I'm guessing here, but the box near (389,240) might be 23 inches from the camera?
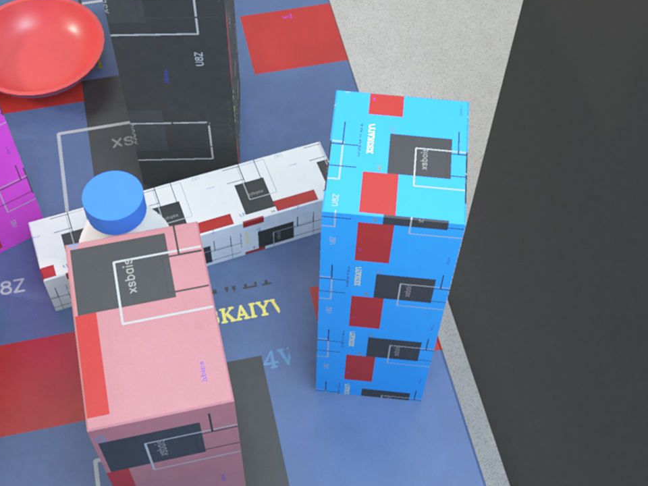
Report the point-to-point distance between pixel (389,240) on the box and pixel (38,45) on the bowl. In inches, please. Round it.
16 inches
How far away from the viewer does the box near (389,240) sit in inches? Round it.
18 inches
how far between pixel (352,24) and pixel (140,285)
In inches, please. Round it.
54 inches
